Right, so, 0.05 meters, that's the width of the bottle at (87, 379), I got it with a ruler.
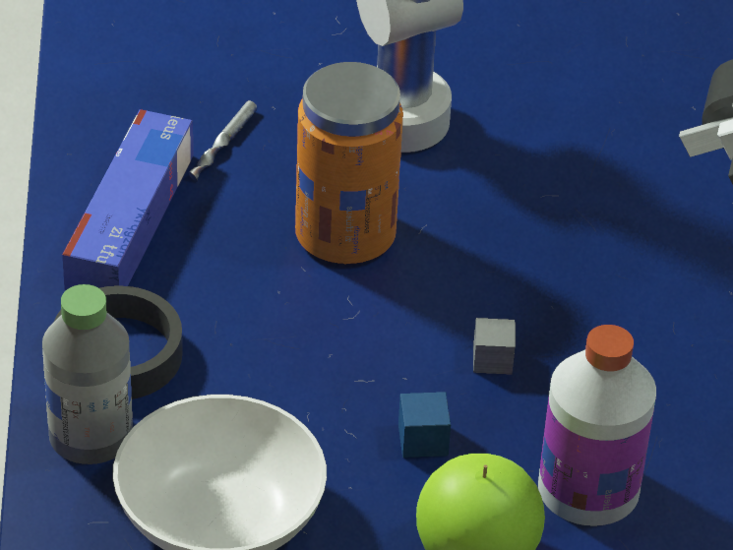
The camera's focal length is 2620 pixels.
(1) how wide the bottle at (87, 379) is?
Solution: 0.05 meters.
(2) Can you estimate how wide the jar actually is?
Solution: Around 0.06 meters.
